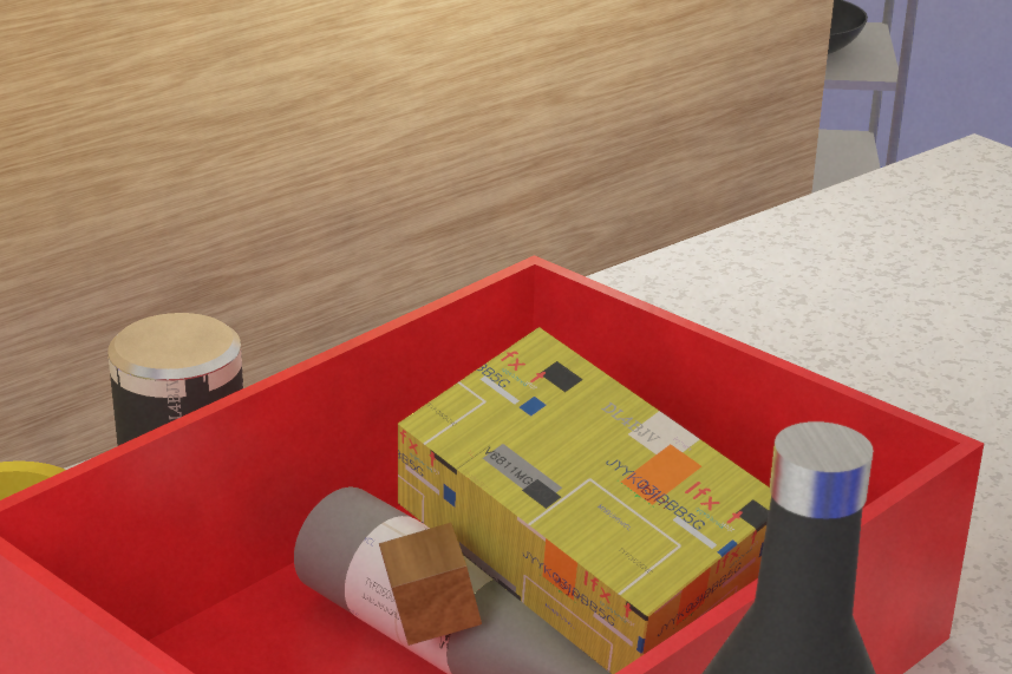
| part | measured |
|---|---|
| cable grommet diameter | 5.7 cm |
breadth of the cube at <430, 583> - 3.7 cm
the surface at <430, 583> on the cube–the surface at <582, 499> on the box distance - 8.2 cm
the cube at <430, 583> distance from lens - 90 cm
